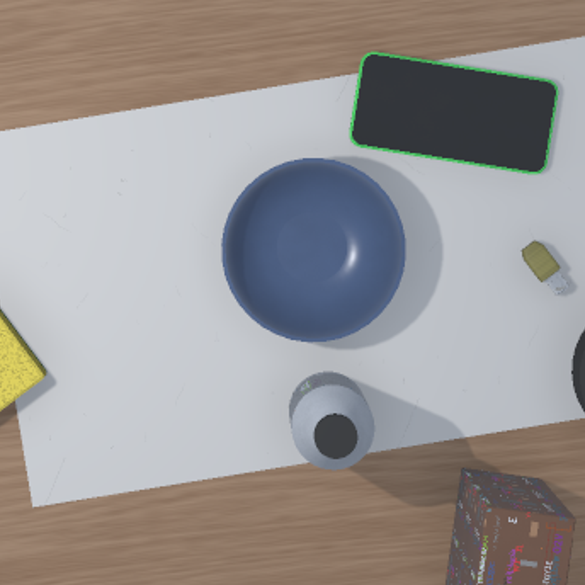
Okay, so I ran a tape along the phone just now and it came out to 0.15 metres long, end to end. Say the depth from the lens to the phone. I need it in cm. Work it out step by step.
Real size = 15.0 cm (given)
Edges: (356, 97), (551, 128)
Size in pixels = sqrt((551 - 356)^2 + (128 - 97)^2) = 197 px
Focal length: about 2700 px
Distance from the camera = focal length * real size / size in pixels = 2700 * 15.0 / 197 = 205.6 cm
